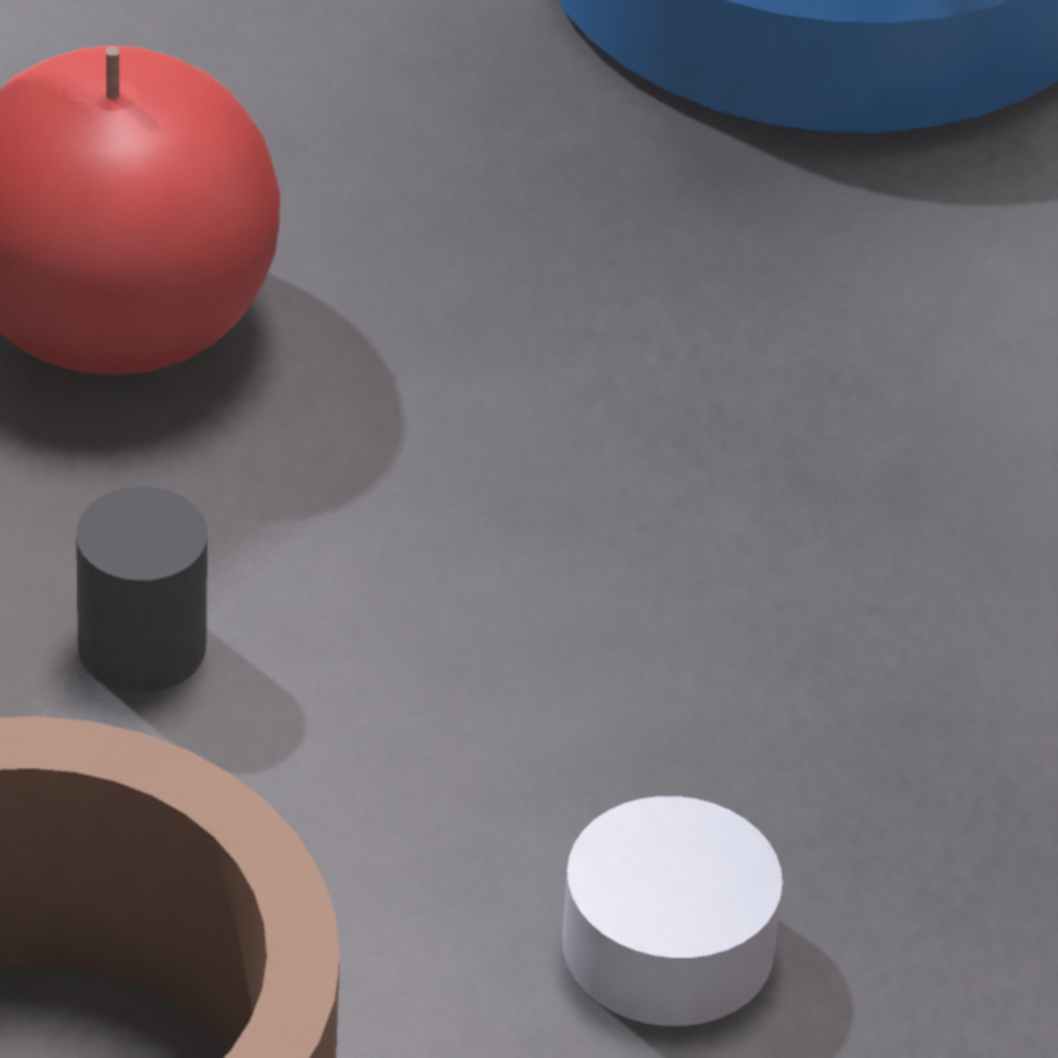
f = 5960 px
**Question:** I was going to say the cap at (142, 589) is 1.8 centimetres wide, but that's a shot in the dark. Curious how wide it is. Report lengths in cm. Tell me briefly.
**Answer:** I'd say 2.2 centimetres.

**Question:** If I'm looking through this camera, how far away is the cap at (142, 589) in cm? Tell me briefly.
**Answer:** Estimated at 100.6 centimetres.

